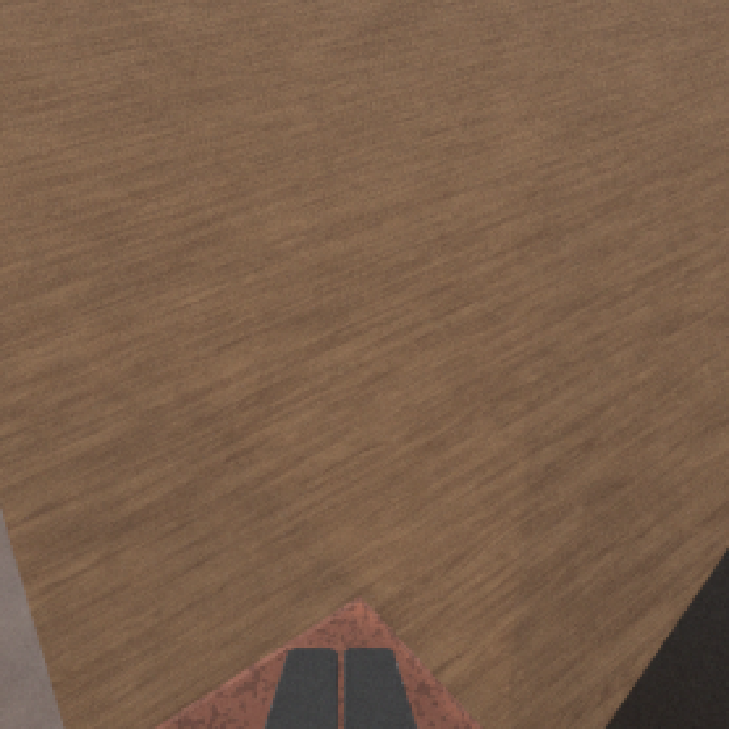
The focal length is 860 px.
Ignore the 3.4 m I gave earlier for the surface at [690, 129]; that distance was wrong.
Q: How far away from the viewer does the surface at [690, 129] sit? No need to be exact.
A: Approximately 2.7 m
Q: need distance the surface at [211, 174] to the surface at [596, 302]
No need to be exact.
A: Approximately 1 m
